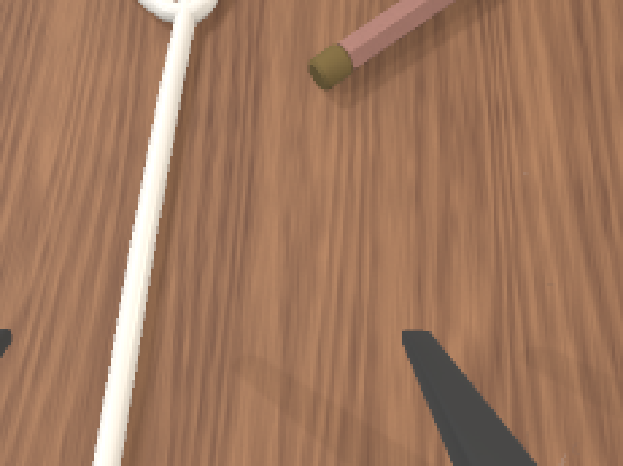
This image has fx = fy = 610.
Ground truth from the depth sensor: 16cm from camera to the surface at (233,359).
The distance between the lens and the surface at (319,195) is 17.7cm.
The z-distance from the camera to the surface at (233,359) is 16cm.
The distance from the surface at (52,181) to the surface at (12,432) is 7.5cm.
